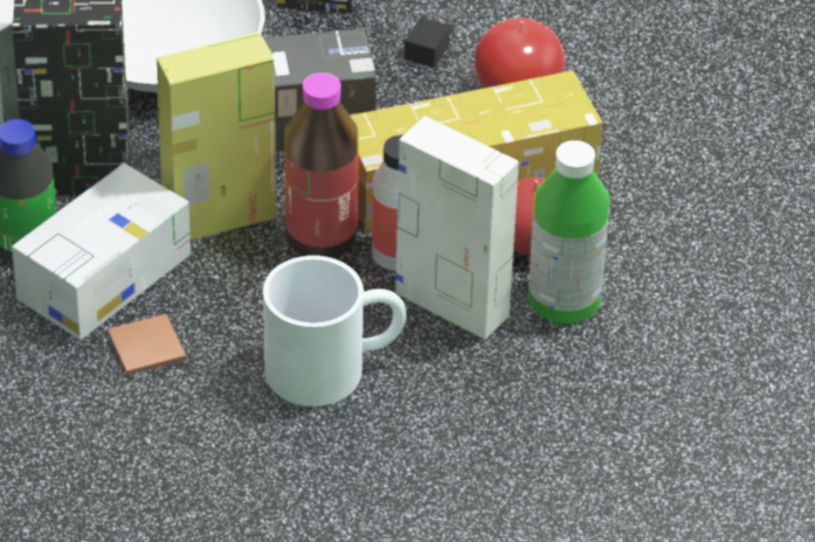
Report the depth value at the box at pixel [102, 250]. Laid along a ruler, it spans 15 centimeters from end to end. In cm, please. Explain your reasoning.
Real size ≈ 15.0 cm (from the question)
Endpoints: (29, 306), (174, 194)
Size in the image = √((174 - 29)² + (306 - 194)²) = 183 px
Focal length ≈ 3110 px
Distance from the camera = focal length · real size / size in the image = 3110 · 15.0 / 183 = 254.9 cm
